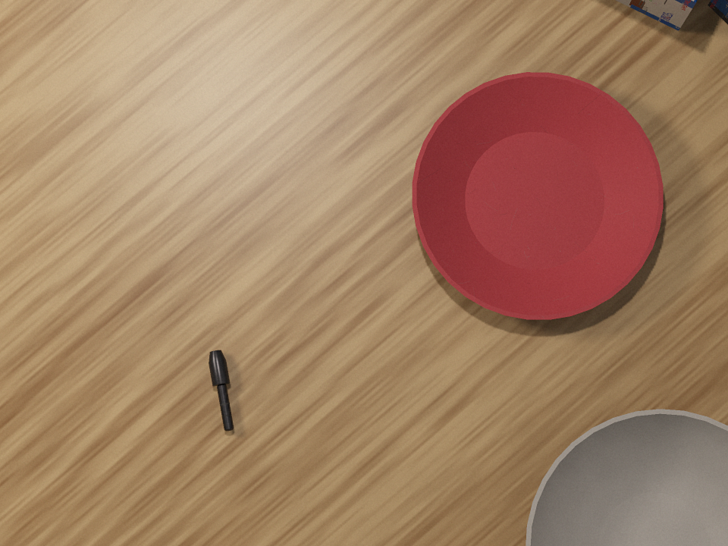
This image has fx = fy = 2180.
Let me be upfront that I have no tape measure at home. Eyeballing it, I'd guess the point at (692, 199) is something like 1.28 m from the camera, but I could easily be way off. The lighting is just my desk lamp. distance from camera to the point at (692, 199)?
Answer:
The point at (692, 199) sits about 1.42 m away.
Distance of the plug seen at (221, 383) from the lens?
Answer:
Roughly 1.39 m from the viewpoint.
